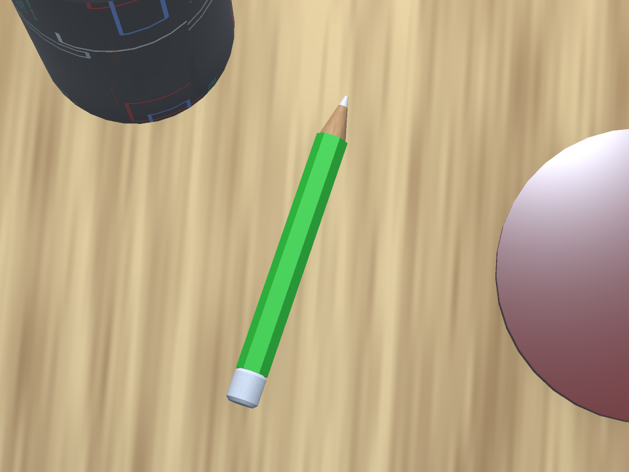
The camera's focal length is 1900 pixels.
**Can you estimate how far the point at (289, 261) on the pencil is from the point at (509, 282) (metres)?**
0.07 m

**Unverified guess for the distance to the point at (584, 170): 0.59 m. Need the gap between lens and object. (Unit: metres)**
0.58 m

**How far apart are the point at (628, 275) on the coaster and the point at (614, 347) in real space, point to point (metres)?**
0.02 m

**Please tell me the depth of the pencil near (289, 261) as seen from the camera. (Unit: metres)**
0.57 m

